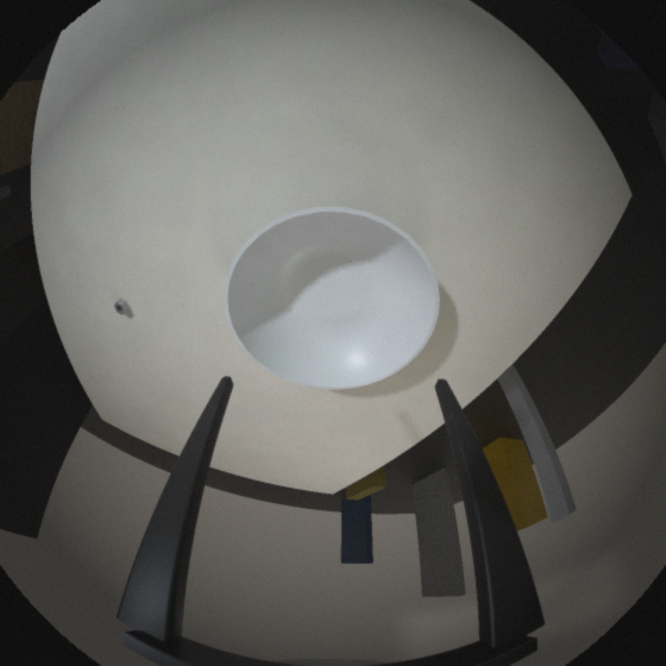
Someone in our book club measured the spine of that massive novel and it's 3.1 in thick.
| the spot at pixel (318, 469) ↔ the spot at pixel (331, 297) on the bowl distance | 15.7 in |
